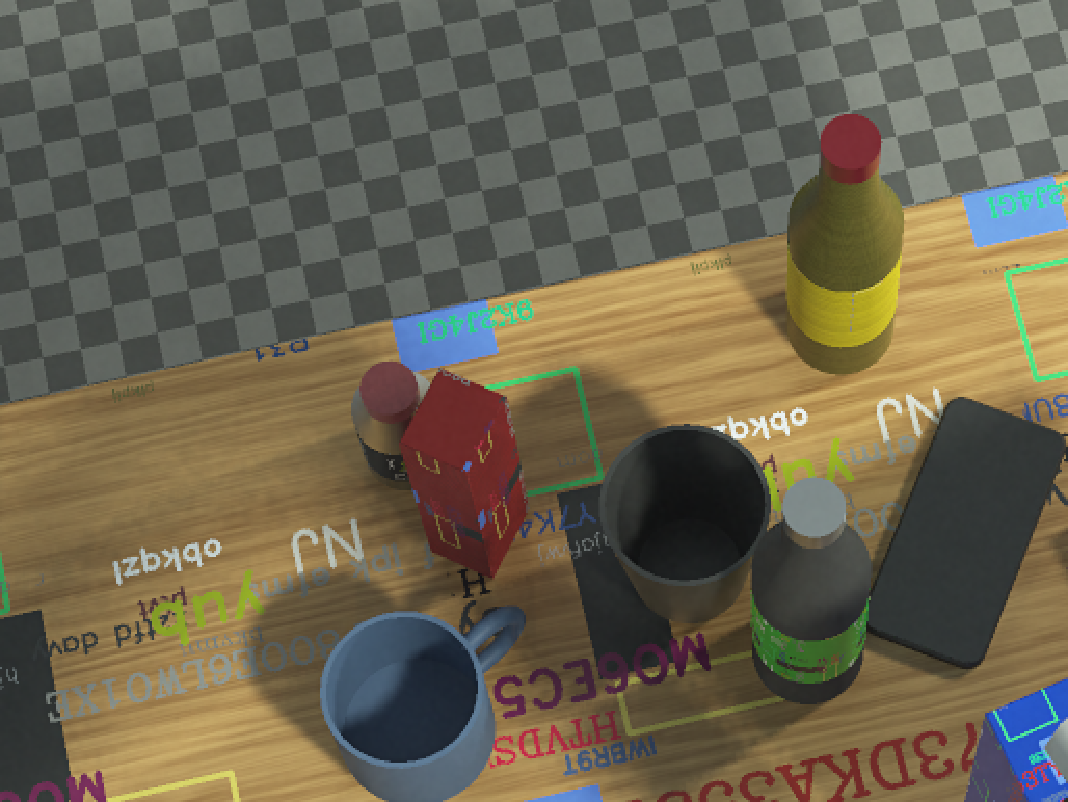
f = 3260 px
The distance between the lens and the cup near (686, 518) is 1.77 m.
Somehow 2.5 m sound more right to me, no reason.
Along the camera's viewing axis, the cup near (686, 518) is 1.77 m out.
